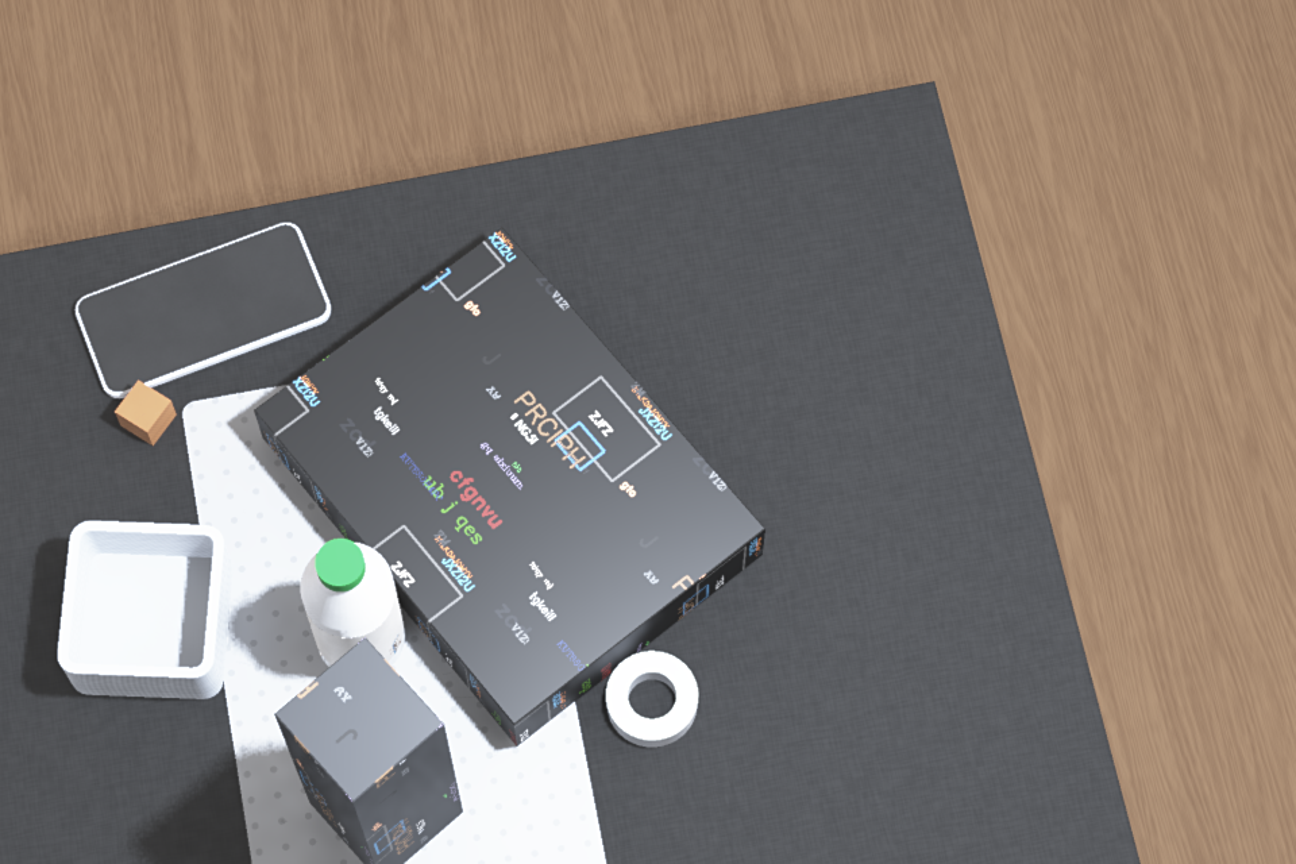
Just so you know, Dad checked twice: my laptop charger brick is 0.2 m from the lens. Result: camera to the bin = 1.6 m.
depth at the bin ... 1.6 m
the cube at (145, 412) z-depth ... 1.6 m
